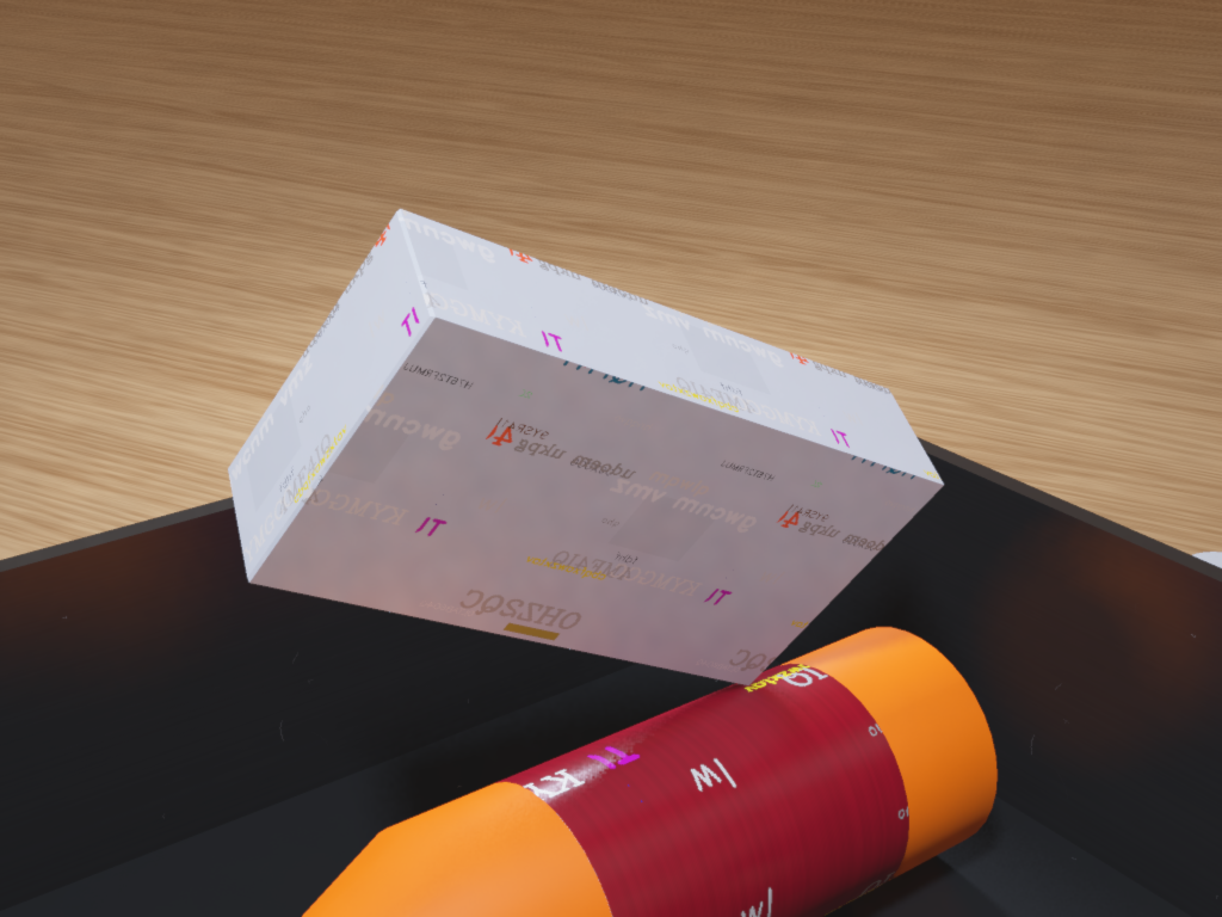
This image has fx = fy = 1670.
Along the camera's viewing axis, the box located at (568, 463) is 425 mm out.
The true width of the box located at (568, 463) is 102 mm.
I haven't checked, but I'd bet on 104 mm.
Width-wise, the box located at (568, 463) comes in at 102 mm.
